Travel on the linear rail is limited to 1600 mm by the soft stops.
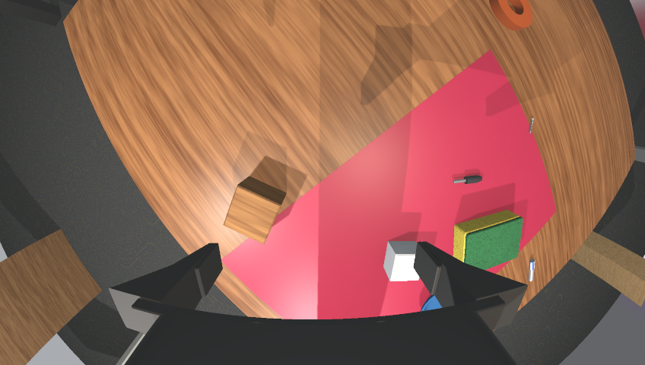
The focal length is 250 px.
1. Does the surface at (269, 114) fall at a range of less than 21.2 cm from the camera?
No.
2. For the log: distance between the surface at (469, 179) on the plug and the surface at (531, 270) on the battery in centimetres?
23.6 cm.
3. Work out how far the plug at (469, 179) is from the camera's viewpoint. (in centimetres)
26.6 cm.
